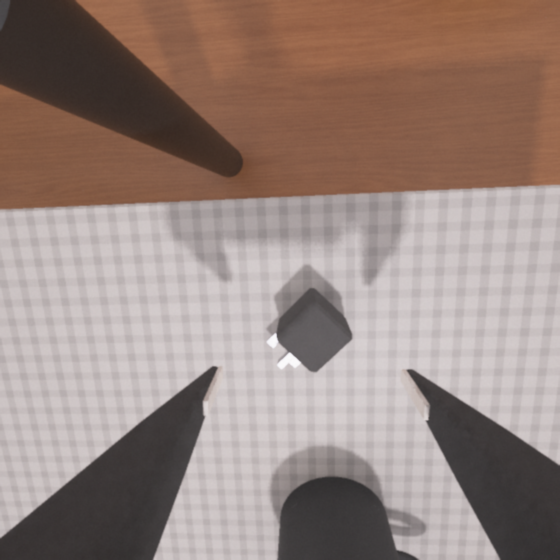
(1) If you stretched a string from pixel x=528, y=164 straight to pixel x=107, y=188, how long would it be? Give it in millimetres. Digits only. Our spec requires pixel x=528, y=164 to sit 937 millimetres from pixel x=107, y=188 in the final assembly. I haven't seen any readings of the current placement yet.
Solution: 1260
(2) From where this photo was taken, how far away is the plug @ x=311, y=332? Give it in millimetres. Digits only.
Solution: 210
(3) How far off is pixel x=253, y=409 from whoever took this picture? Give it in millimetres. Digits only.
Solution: 272
